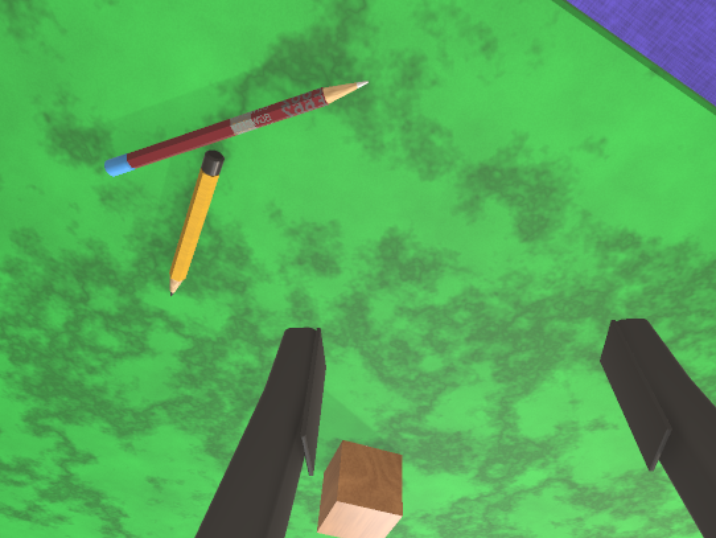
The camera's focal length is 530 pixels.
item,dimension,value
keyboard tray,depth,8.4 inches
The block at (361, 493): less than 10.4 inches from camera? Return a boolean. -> False
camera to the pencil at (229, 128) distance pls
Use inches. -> ~9.4 inches
